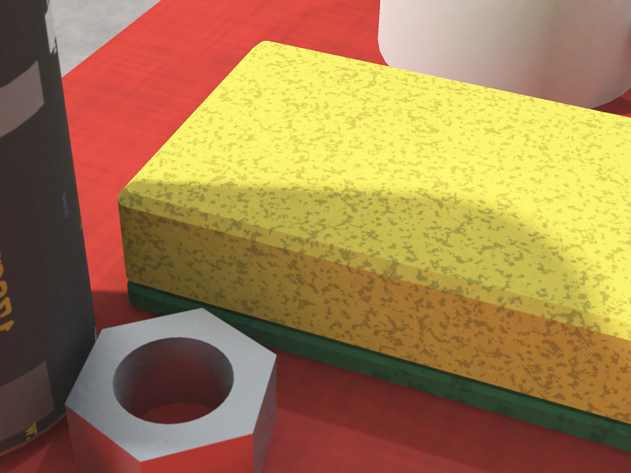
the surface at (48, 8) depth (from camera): 16.1 cm.
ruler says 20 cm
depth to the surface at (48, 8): 20 cm.
